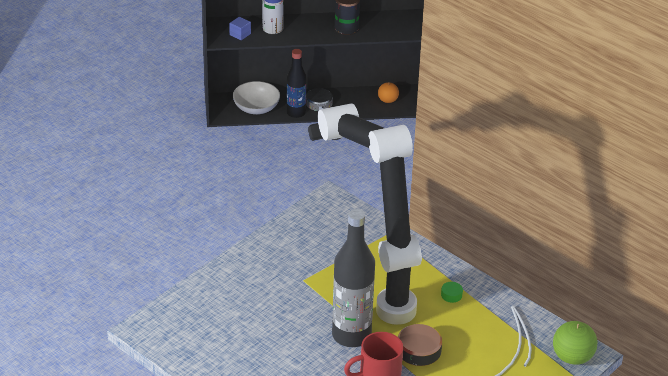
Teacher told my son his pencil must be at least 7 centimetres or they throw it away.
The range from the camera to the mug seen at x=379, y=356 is 313 centimetres.
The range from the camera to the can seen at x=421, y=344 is 312 centimetres.
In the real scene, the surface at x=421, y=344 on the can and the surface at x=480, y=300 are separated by 21 centimetres, point to point.
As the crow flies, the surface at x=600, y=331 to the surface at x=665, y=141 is 57 centimetres.
